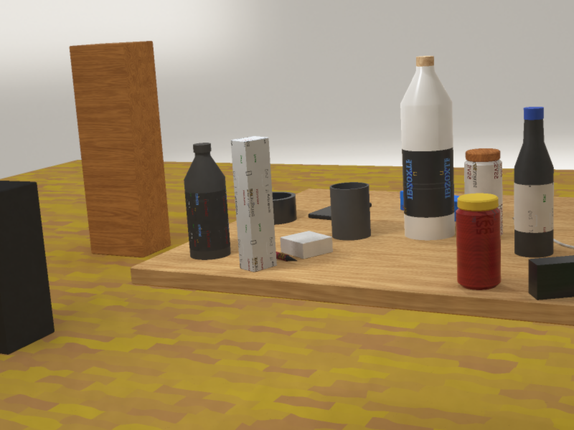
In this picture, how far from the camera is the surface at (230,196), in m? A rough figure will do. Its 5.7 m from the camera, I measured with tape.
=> 5.7 m
